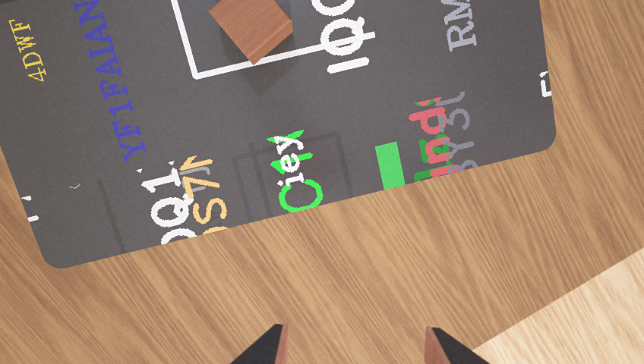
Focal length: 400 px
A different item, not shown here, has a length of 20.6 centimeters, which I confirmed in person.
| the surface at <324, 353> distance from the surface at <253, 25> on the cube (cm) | 21.2 |
